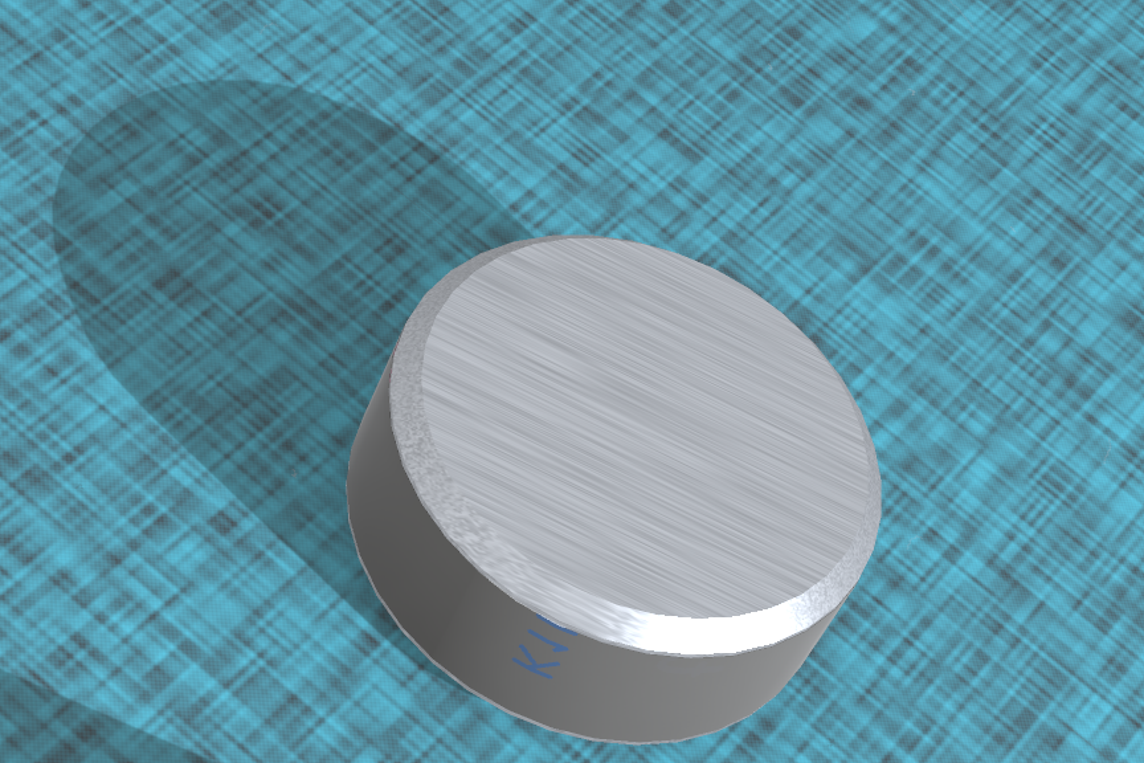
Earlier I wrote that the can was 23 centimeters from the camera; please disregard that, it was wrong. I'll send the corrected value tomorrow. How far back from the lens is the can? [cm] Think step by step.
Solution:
Physical size ≈ 8.2 cm
Opposite edges: (388, 362), (832, 618)
Apparent size = √((832 − 388)² + (618 − 362)²) = 513 px
Focal length ≈ 3330 px
Depth = focal length × physical size ÷ apparent size = 3330 × 8.2 ÷ 513 = 53.2 cm
